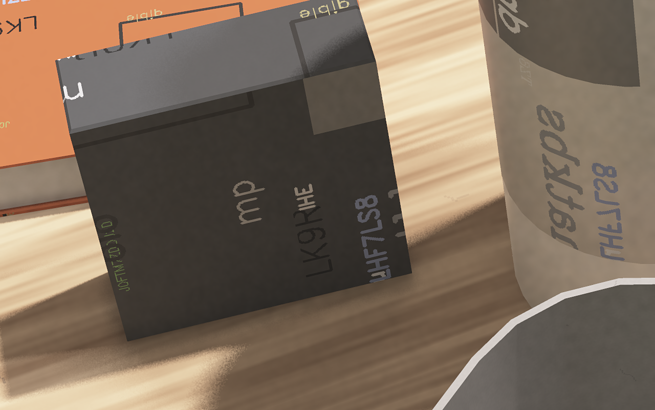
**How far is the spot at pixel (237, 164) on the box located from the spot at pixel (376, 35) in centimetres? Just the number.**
12.7

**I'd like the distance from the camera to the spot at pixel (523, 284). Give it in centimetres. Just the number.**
80.6

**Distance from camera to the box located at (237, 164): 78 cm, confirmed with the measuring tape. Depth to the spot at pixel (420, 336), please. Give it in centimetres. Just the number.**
80.6

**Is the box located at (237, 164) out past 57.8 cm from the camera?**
yes

